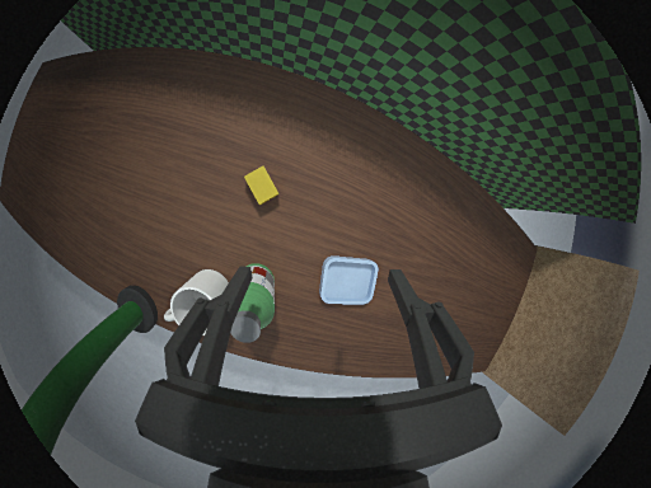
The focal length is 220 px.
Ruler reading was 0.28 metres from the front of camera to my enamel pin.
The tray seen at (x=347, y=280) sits 0.36 metres from the camera.
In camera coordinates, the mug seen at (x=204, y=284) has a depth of 0.25 metres.
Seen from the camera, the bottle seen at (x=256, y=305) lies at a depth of 0.21 metres.
